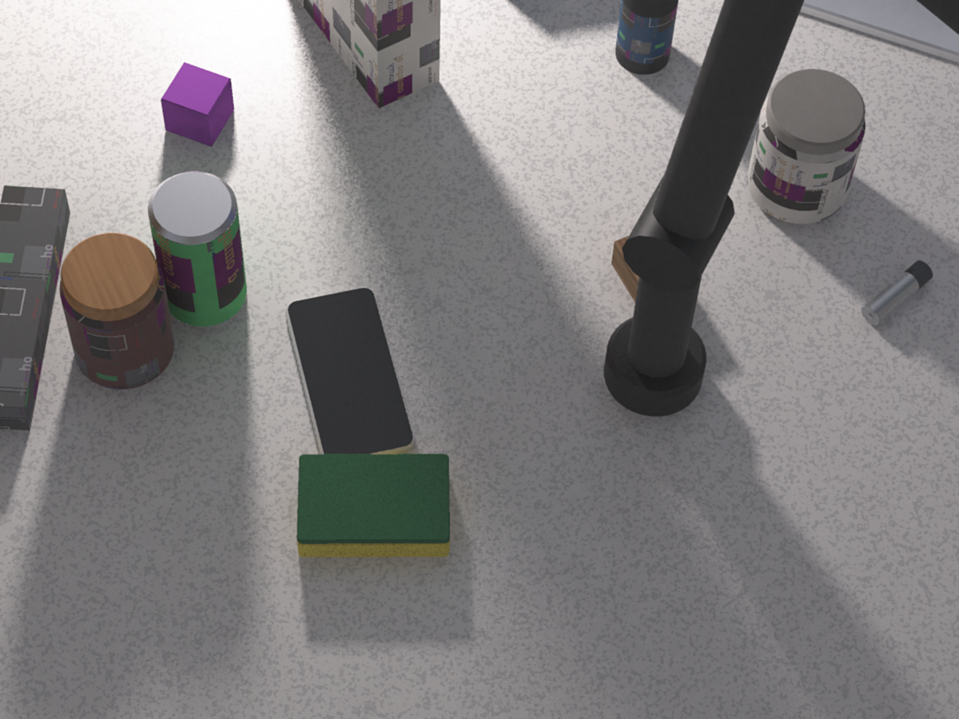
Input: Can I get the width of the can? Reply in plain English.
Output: About 0.2 ft.
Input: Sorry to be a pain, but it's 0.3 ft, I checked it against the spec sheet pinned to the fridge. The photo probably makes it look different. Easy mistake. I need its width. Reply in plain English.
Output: 0.3 ft
